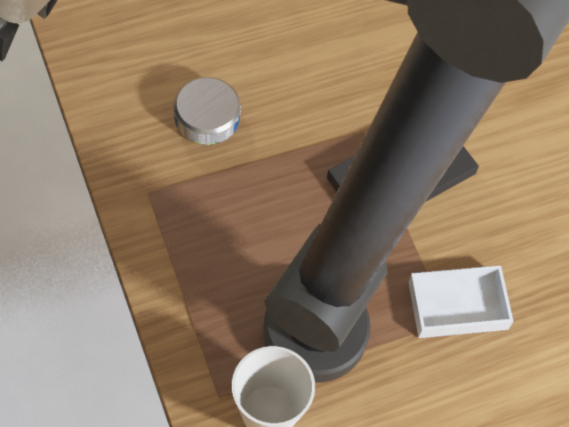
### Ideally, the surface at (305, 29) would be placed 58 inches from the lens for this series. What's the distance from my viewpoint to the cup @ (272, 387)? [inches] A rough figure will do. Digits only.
55

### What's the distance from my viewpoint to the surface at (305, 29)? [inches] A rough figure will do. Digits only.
64

